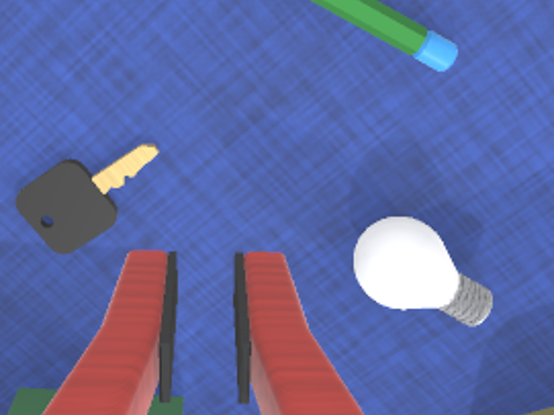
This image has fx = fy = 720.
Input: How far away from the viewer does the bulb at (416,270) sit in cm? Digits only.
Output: 19.2
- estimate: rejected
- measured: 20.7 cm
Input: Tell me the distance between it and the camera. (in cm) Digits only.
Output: 20.7
